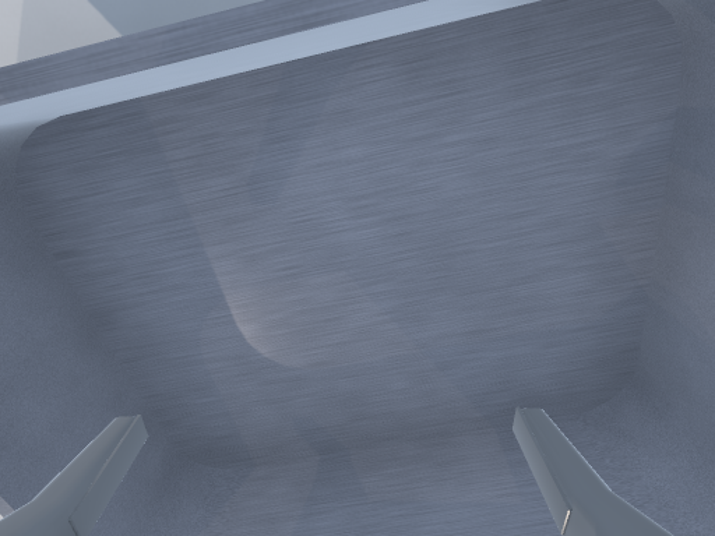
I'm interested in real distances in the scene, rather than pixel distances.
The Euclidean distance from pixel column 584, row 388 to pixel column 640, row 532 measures 111 mm.
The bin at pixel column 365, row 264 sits 138 mm from the camera.
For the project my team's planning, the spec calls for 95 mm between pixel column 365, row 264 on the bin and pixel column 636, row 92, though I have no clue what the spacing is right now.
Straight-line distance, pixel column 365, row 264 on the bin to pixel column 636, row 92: 98 mm.
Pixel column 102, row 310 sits 144 mm from the camera.
